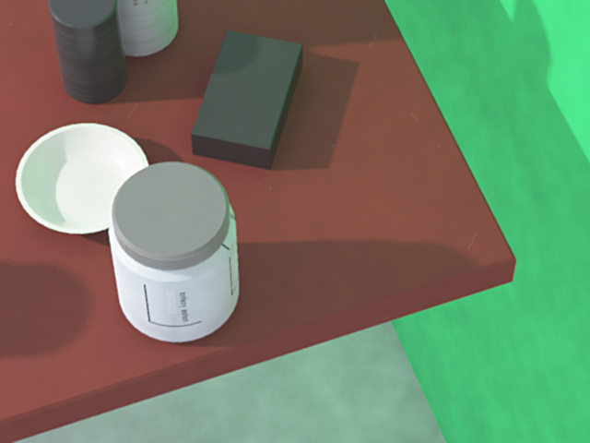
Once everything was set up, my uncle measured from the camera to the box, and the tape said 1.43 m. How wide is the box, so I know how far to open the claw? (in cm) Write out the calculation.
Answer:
Distance from the camera = 143.0 cm (from the question)
Endpoints: (206, 86), (288, 112)
Size in the image = √((288 - 206)² + (112 - 86)²) = 86 px
Focal length ≈ 1840 px
Real size = distance from the camera · size in the image / focal length = 143.0 · 86 / 1840 = 6.7 cm
